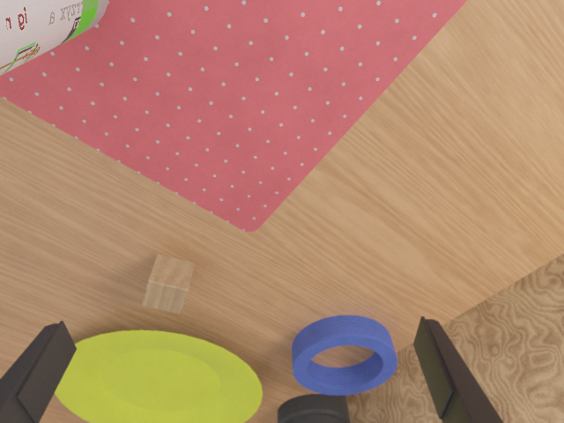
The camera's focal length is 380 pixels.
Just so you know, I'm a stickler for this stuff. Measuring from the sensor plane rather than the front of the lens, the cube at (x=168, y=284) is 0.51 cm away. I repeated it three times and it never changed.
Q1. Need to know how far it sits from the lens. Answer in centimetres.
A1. It looks closer to 29.1 cm, so I'd double-check that 0.51 cm.

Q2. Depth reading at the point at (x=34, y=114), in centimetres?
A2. 24 cm

